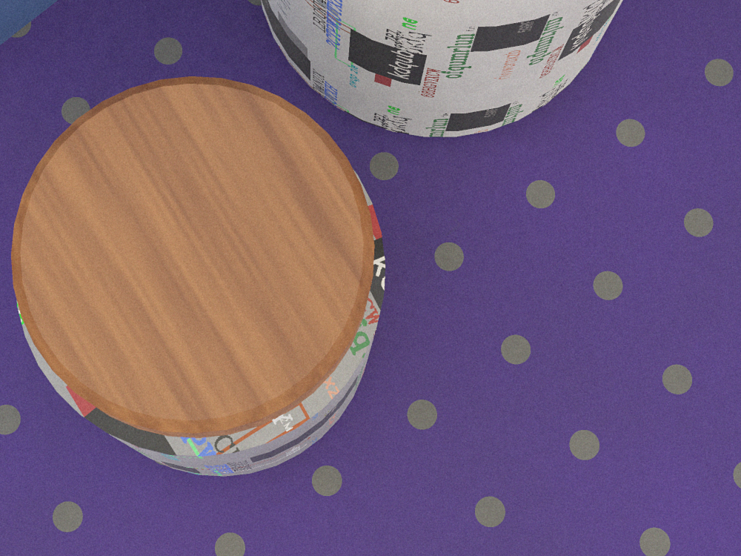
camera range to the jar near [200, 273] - 26 centimetres.
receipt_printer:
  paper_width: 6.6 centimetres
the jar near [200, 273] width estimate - 7 centimetres.
